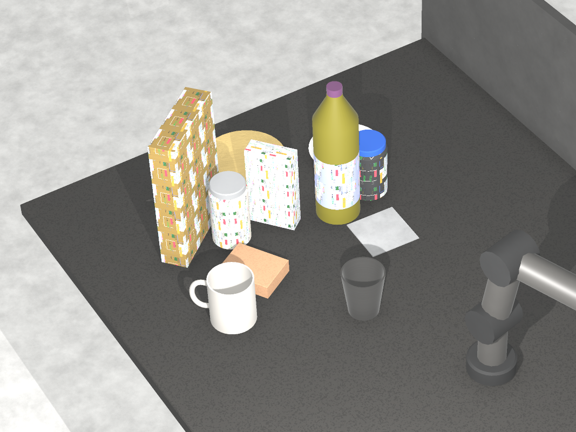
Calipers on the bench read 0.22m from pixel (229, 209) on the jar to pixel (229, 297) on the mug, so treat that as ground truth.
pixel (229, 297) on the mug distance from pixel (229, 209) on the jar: 0.22m
